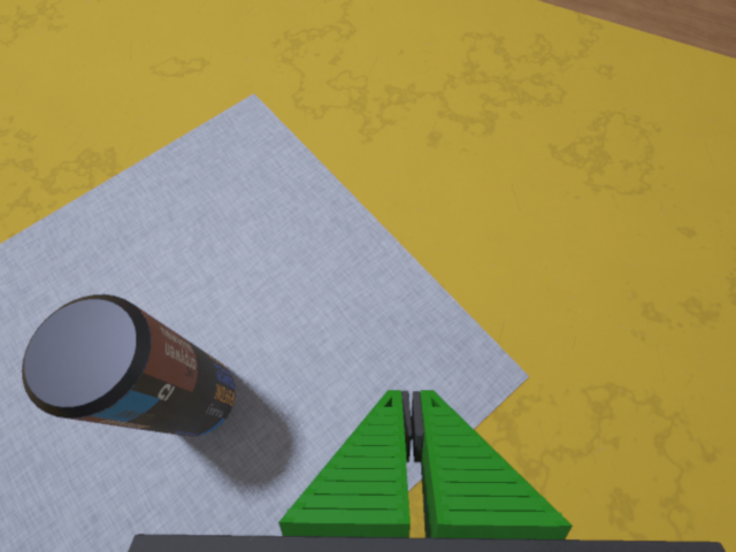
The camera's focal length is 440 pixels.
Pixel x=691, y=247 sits 34.7 centimetres from the camera.
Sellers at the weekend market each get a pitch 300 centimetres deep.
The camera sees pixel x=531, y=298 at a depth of 33.2 centimetres.
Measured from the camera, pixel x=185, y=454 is 29.1 centimetres away.
